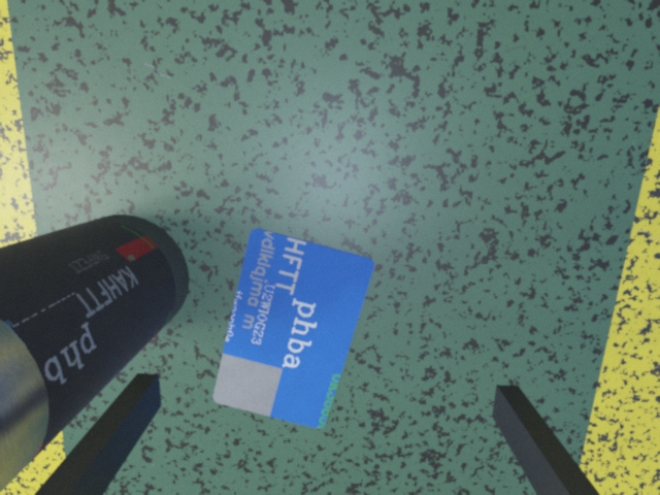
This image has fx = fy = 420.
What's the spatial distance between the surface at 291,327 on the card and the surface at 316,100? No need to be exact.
10 centimeters
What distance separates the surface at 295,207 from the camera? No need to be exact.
17 centimeters
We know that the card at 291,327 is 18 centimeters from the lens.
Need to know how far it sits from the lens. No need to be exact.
18 centimeters
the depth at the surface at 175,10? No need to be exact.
15 centimeters
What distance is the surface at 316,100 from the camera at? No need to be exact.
16 centimeters
